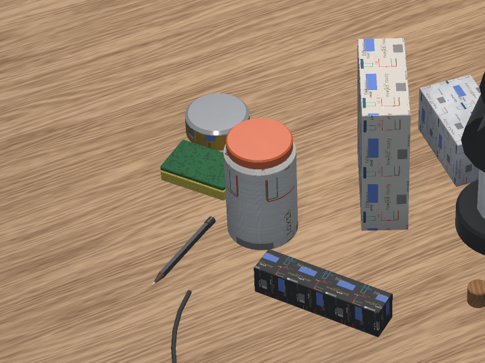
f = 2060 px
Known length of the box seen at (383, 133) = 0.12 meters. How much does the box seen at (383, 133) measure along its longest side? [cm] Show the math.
Actual span ≈ 12.0 cm (from the question)
Answer: 12.0 cm
